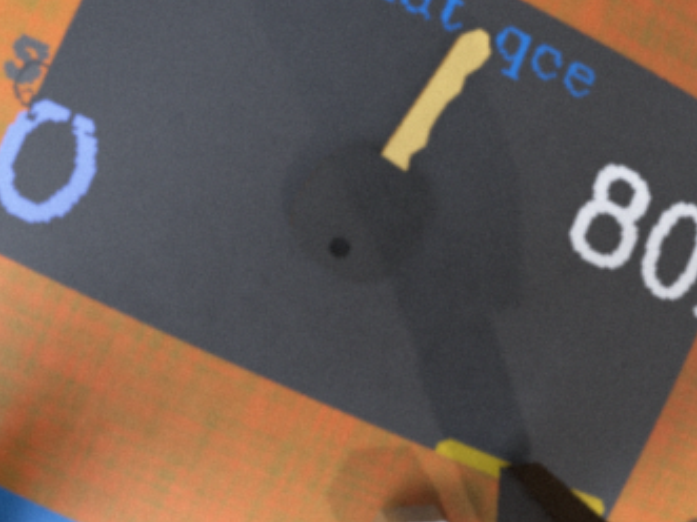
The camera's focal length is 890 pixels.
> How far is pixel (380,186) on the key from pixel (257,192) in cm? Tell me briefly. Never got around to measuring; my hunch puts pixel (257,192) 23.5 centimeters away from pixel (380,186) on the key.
Close to 2.3 centimeters.
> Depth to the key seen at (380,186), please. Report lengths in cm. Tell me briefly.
Estimated at 16.3 centimeters.
